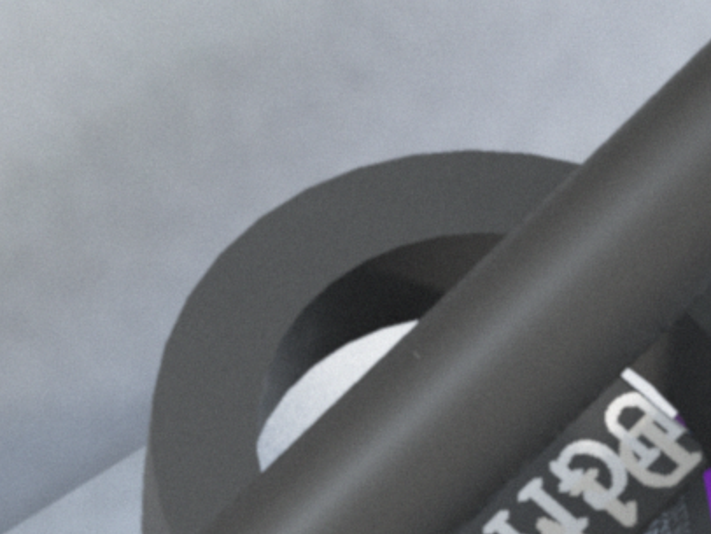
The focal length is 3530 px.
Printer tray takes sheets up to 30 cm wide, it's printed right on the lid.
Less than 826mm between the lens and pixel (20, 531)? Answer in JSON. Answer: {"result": true}
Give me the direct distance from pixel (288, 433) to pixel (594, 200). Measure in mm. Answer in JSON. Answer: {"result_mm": 190}
